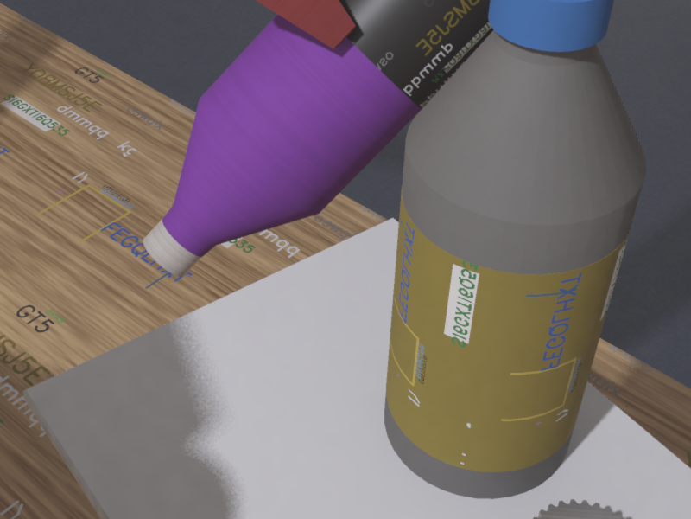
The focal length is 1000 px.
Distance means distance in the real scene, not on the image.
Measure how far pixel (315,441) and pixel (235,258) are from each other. 49.5 centimetres
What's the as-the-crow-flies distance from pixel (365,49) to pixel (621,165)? 23.8 centimetres
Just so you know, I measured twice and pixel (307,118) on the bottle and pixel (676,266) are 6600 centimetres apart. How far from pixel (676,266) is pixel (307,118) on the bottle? I think there's been a mix-up: it looks like 154.5 centimetres, not 6600 centimetres.
